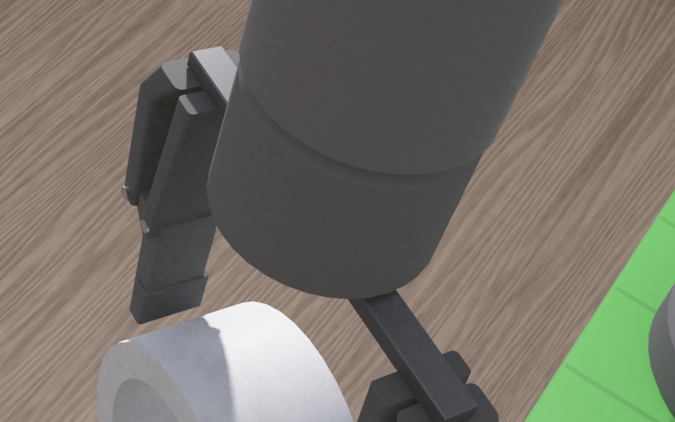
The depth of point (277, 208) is 286 mm.
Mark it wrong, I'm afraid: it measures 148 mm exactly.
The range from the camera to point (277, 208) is 148 mm.
